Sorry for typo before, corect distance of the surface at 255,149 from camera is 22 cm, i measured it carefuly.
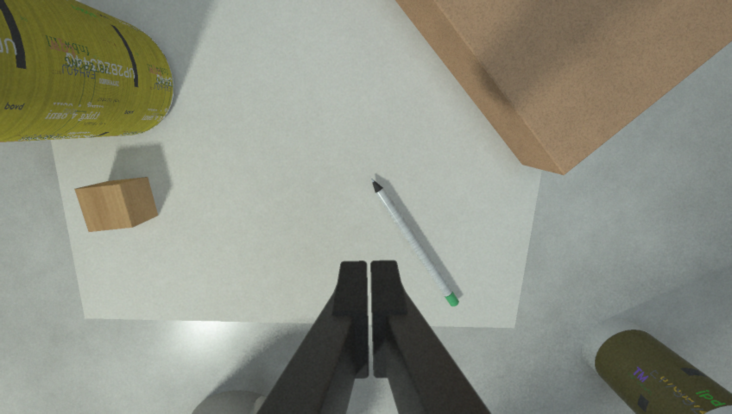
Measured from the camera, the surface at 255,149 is 22 cm away.
